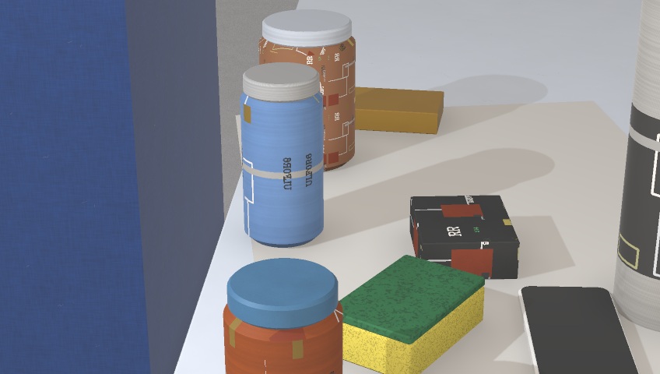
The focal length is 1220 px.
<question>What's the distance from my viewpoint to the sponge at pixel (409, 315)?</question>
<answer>808 millimeters</answer>
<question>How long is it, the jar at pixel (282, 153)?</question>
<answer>148 millimeters</answer>
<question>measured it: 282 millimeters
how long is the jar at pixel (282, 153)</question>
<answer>282 millimeters</answer>
